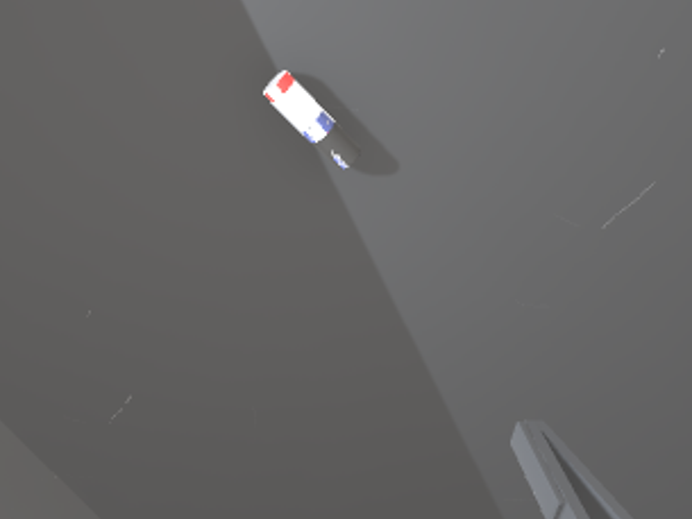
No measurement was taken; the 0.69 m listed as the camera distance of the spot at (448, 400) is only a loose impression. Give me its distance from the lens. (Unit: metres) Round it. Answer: 0.47 m
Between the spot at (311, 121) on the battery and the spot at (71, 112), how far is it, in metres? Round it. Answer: 0.14 m
